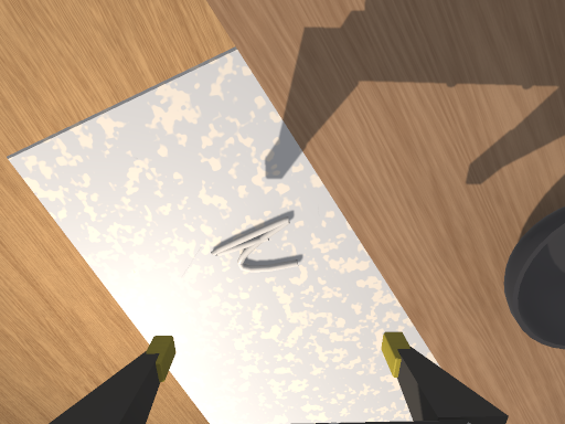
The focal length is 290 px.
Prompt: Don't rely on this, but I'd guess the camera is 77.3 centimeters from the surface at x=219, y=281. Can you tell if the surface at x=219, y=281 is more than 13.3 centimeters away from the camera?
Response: yep

